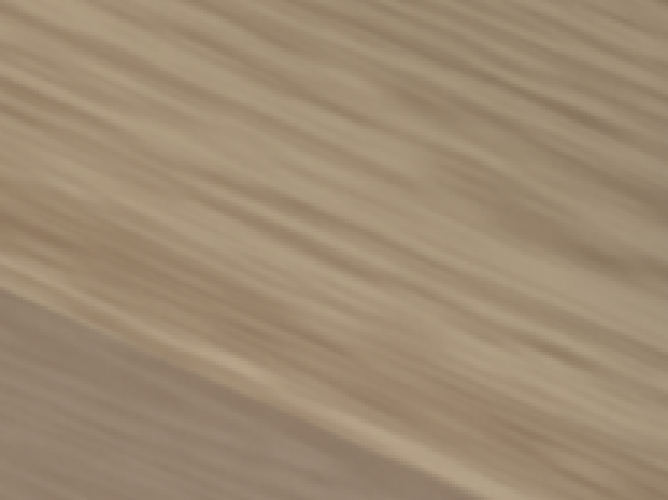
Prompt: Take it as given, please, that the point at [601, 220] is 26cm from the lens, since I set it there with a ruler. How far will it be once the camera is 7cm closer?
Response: That comes to 19cm.

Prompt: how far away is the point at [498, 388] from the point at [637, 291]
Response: Straight line: 5.2cm.

